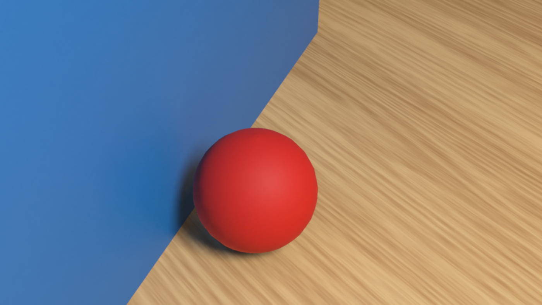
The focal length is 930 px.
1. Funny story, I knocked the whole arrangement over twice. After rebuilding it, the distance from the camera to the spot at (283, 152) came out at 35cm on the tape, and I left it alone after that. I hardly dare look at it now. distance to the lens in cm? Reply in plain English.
It's 35cm away.
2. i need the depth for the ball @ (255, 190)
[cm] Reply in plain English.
Depth: 34cm.
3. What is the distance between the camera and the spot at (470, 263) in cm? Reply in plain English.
37cm from the camera.
